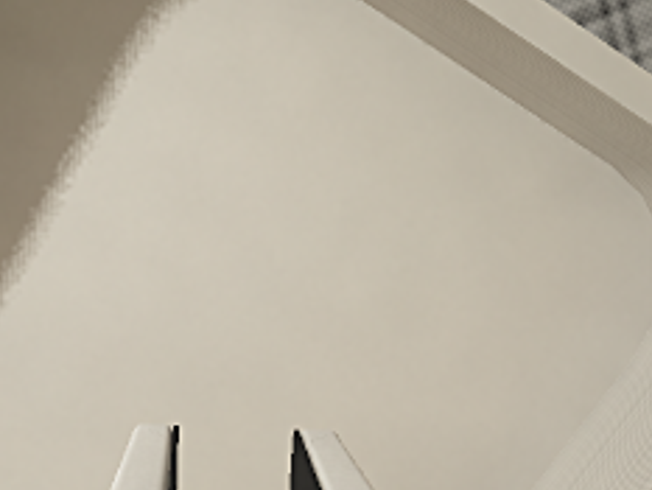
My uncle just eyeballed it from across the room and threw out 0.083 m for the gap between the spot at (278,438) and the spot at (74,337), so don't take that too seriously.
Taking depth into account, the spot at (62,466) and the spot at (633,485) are 0.139 m apart.
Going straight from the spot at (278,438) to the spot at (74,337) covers 0.061 m.
